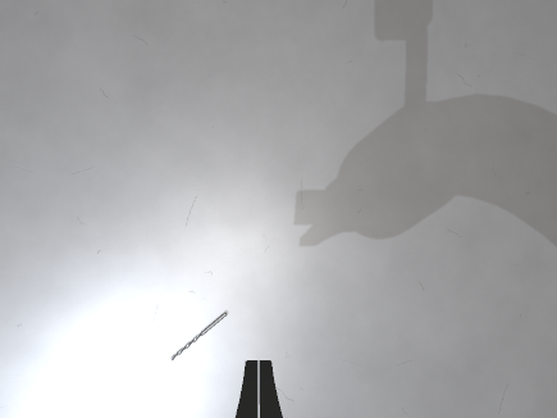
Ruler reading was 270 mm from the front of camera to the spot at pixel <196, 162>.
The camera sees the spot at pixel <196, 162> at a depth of 270 mm.
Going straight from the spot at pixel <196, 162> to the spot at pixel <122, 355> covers 168 mm.
